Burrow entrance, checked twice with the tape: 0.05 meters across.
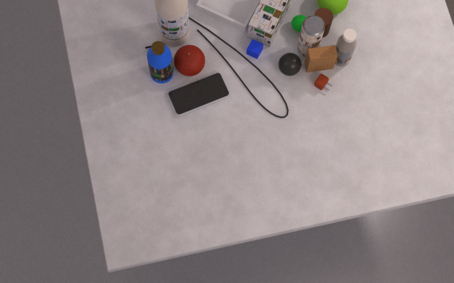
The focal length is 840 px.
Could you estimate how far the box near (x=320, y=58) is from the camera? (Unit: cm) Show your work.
Real size ≈ 8.1 cm
Opposite edges: (304, 60), (337, 56)
Size in the image = √((337 − 304)² + (60 − 56)²) = 33 px
Distance = focal length × real size / size in the image = 840 × 8.1 / 33 = 206.2 cm
